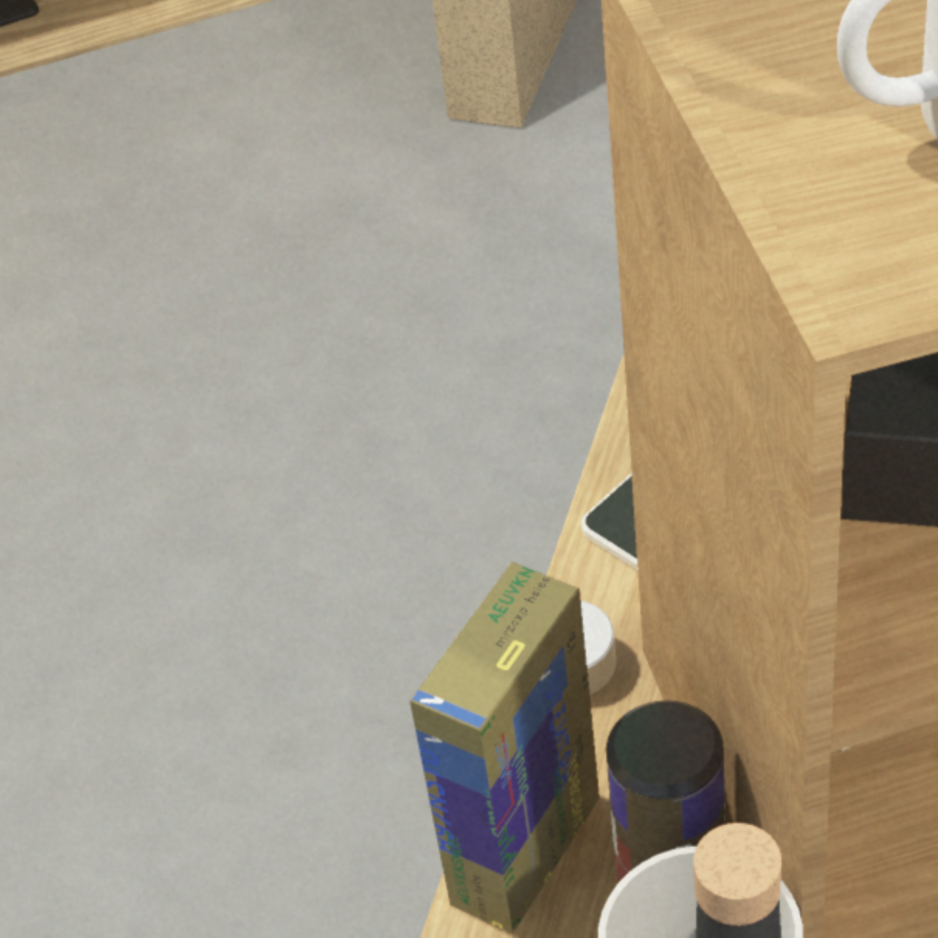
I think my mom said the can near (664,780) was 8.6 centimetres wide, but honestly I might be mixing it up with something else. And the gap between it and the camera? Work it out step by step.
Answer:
Physical size ~ 5.2 cm
Endpoints: (609, 794), (723, 784)
Size in pixels = sqrt((723 - 609)**2 + (794 - 784)**2) = 114 px
Focal length ~ 2200 px
Depth = focal length * physical size / size in pixels = 2200 * 5.2 / 114 = 100.4 cm
